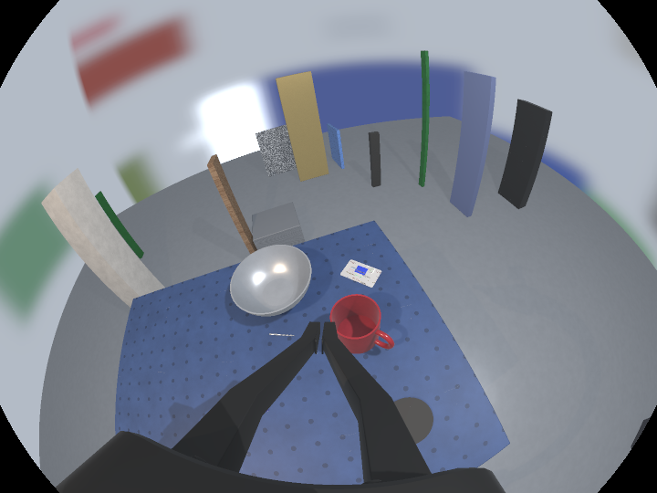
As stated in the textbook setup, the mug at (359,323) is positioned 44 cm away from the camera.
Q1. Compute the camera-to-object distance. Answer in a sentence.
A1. No need to estimate: it's 44 cm.

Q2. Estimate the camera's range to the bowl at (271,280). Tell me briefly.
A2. 55.3 cm.

